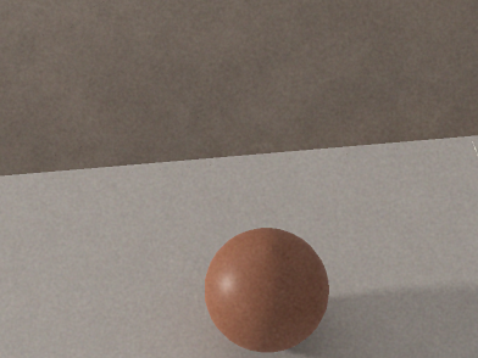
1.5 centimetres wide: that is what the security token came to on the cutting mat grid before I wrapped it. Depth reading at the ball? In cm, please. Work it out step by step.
Actual size ≈ 4.1 cm
Endpoints: (205, 289), (328, 289)
Size in pixels = 328 − 205 = 123 px
Focal length ≈ 1360 px
Depth = focal length × actual size ÷ size in pixels = 1360 × 4.1 ÷ 123 = 45.3 cm
